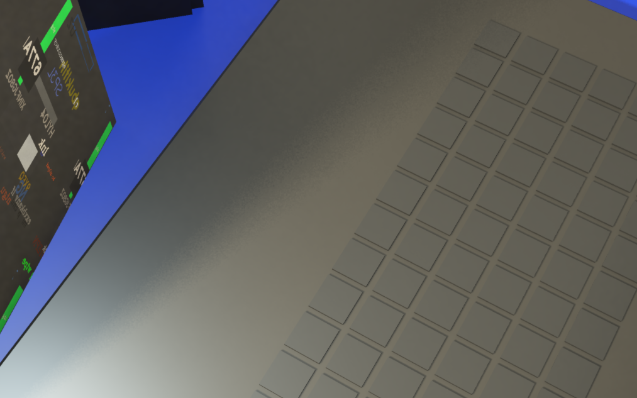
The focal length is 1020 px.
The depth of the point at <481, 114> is 456 millimetres.
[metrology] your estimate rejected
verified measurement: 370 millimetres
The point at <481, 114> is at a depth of 370 millimetres.
